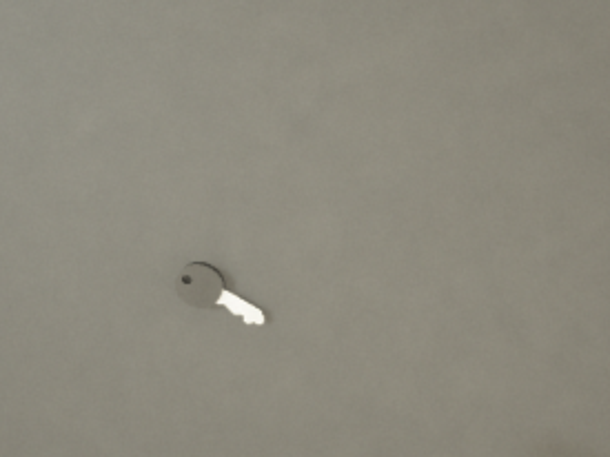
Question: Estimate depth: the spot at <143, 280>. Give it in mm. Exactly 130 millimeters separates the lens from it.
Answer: 130 millimeters.

